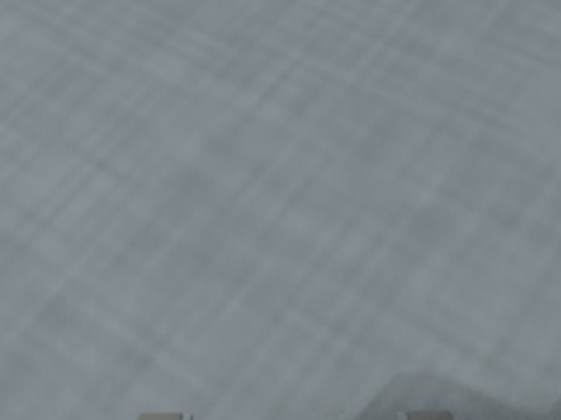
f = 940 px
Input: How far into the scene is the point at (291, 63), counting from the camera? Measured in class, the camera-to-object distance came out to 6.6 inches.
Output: 6.6 inches
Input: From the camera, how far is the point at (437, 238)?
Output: Approximately 5.6 inches
